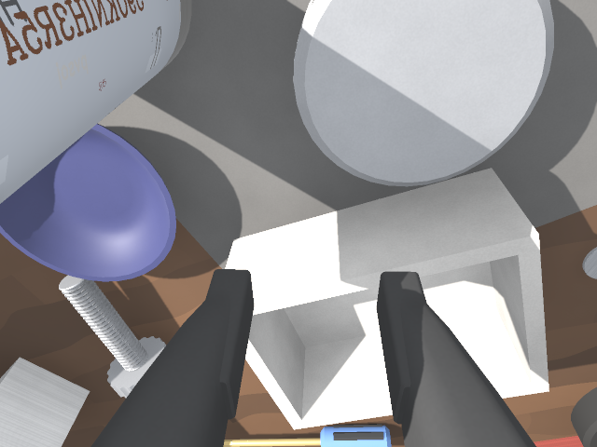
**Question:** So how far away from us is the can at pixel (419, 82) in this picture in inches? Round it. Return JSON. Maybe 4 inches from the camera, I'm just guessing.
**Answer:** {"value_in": 5}

